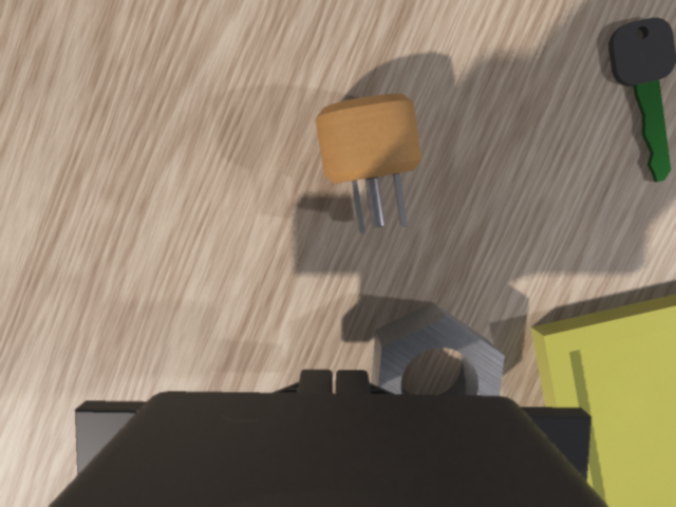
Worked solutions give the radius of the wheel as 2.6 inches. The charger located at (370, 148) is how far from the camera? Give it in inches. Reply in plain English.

The charger located at (370, 148) is at a depth of 5.6 inches.

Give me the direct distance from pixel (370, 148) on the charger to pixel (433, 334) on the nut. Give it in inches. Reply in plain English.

The segment joining pixel (370, 148) on the charger and pixel (433, 334) on the nut has a length of 2.4 inches.

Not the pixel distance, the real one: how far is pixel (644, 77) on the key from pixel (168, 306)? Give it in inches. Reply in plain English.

Between pixel (644, 77) on the key and pixel (168, 306), the distance is 6.9 inches.

